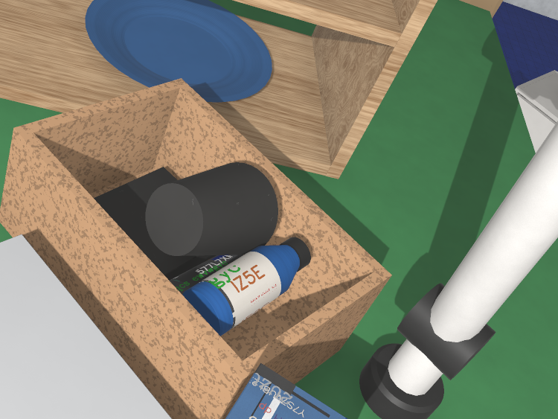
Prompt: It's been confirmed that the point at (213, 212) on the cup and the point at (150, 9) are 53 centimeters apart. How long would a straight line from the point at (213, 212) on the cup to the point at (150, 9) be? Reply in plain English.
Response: 53 centimeters, as you mentioned.

